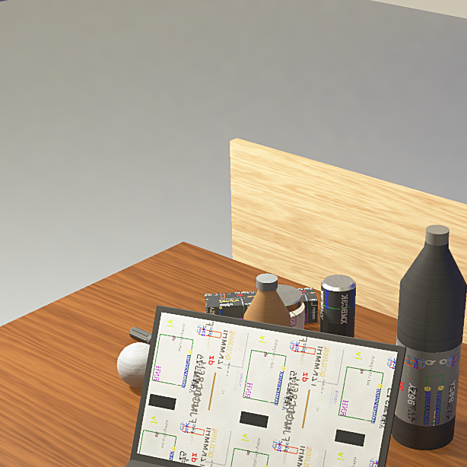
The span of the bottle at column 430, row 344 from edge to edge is 0.3 feet.
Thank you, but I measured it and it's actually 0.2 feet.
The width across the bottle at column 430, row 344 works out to 0.2 feet.
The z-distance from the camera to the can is 4.1 feet.
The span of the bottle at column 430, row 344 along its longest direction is 0.7 feet.
